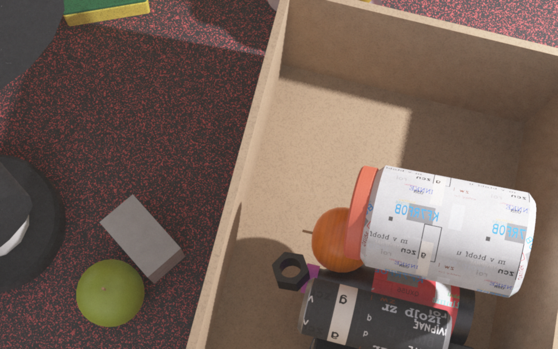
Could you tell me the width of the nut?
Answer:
1.3 inches
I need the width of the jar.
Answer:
3.4 inches
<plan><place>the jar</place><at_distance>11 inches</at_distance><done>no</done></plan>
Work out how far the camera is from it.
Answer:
23 inches
